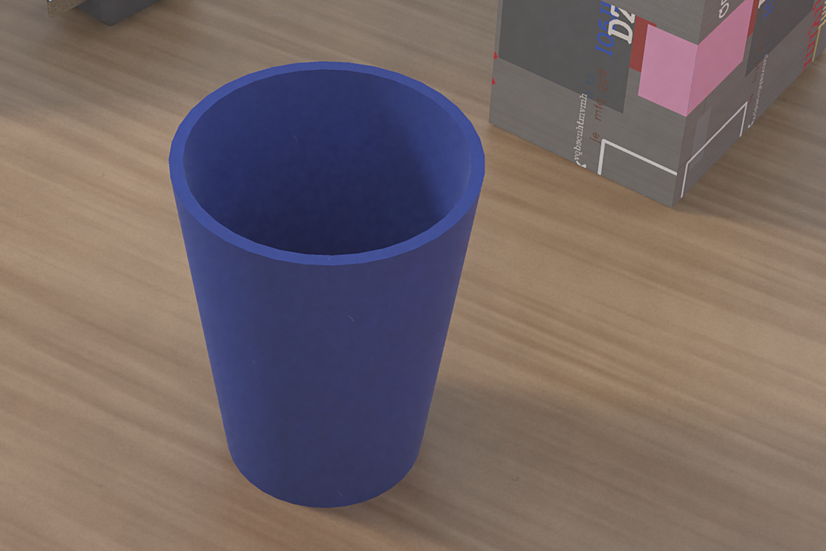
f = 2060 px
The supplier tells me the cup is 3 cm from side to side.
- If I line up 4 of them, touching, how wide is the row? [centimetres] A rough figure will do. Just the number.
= 12
